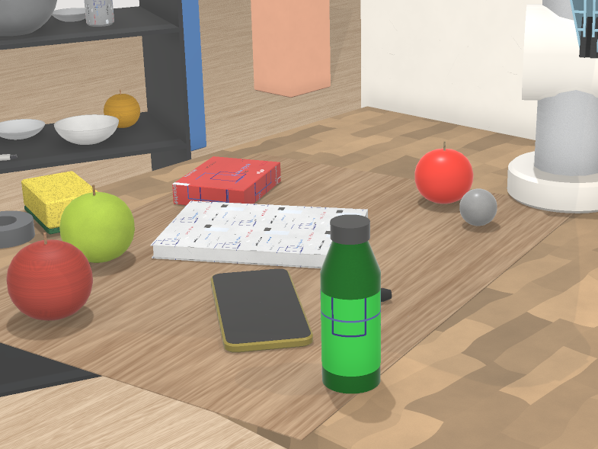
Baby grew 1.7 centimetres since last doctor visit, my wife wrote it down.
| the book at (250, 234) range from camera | 114.4 centimetres |
